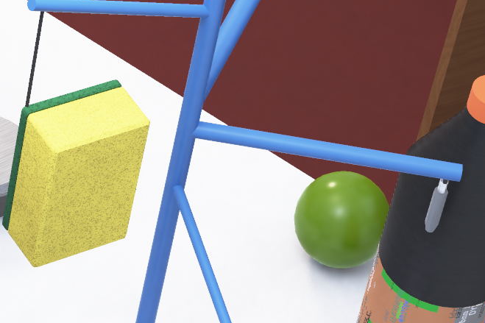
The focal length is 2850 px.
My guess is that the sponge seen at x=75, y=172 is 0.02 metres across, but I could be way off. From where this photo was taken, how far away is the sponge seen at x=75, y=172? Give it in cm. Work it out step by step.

True span ≈ 7.4 cm
Endpoints: (12, 162), (136, 183)
Apparent span = √((136 − 12)² + (183 − 162)²) = 126 px
Distance = focal length × true span ÷ apparent span = 2850 × 7.4 ÷ 126 = 167.4 cm
